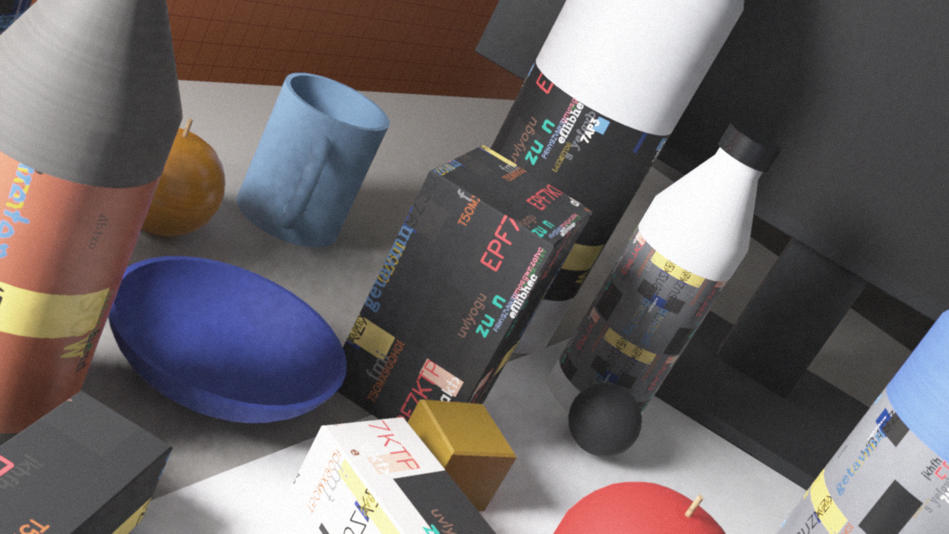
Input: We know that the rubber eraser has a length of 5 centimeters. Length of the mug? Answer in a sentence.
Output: It's 10.5 centimeters long.
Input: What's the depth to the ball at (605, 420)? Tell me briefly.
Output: Roughly 57.5 centimeters from the viewpoint.
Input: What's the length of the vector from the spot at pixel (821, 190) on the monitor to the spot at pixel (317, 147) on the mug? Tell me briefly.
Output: Estimated: 32.6 centimeters.
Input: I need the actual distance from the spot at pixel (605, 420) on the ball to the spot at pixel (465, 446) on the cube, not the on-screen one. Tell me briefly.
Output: Roughly 11.9 centimeters.
